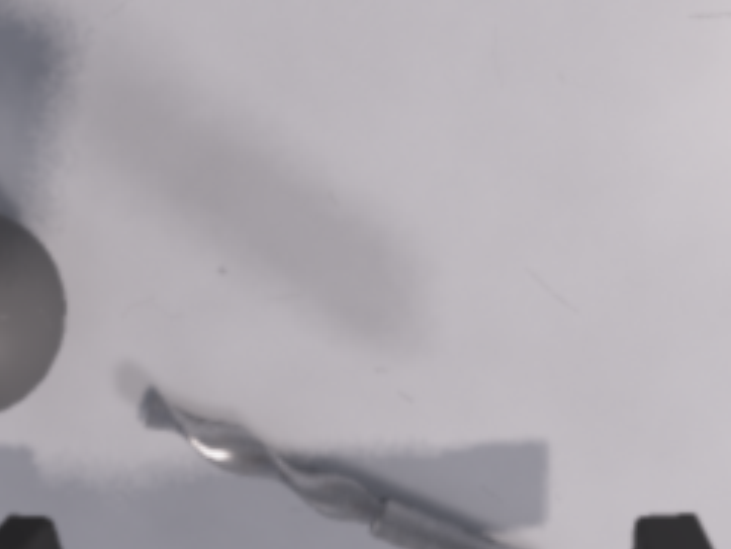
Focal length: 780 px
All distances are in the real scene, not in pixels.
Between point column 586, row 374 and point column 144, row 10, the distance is 4.4 inches.
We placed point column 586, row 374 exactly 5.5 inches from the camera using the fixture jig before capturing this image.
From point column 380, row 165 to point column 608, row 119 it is 1.6 inches.
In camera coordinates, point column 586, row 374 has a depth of 5.5 inches.
